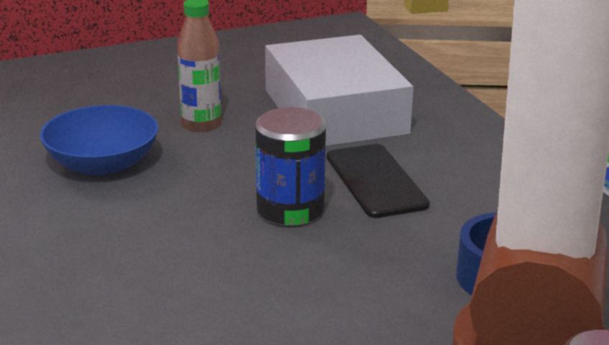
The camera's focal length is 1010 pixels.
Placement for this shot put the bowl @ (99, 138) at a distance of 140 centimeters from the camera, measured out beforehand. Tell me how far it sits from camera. 140 centimeters
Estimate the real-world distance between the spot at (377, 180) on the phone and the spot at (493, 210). approximately 15.3 centimeters
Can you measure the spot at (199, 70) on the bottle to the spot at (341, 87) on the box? approximately 19.8 centimeters
